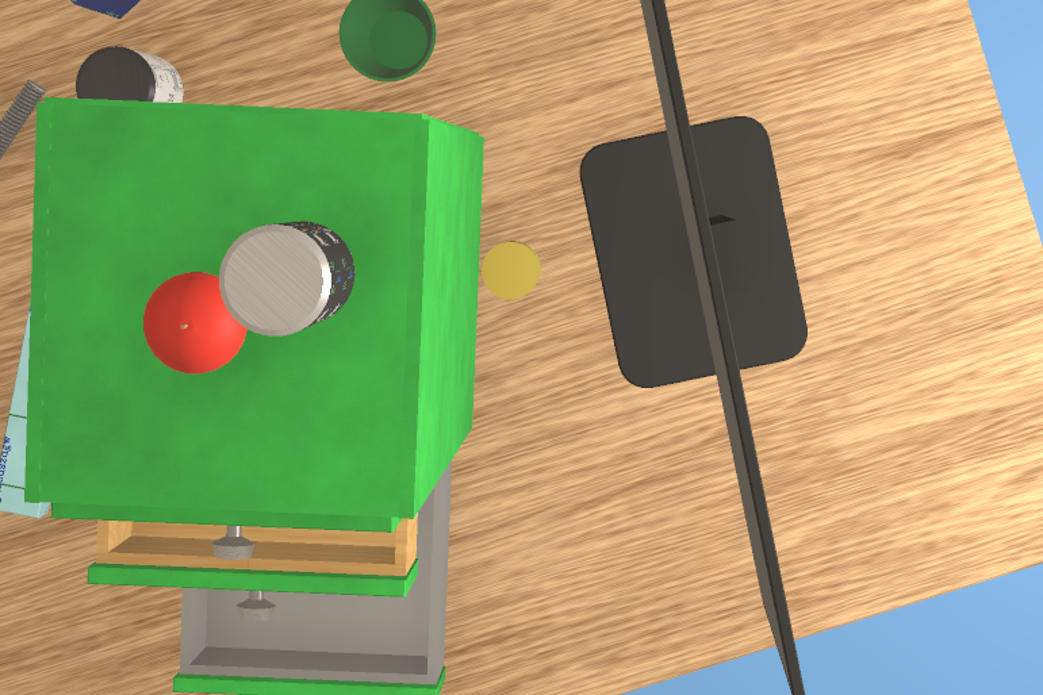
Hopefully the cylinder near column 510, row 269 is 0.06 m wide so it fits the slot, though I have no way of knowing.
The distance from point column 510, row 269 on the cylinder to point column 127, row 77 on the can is 0.36 m.
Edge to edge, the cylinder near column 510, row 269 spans 0.05 m.
